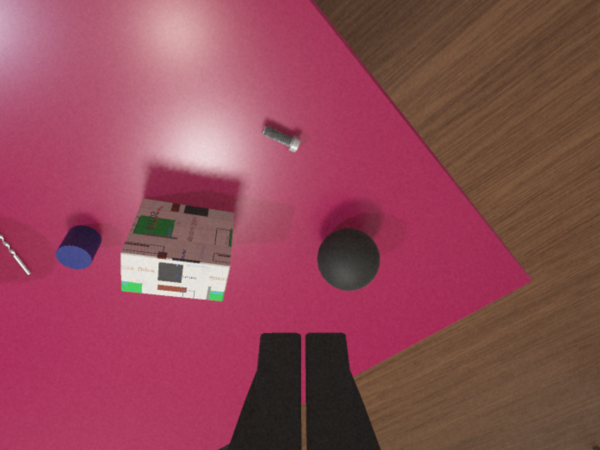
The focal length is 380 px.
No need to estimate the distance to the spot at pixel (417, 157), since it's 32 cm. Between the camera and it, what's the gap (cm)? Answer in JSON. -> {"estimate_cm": 32}
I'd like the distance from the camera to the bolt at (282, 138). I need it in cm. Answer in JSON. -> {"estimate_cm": 28.7}
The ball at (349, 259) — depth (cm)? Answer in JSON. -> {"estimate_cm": 31.9}
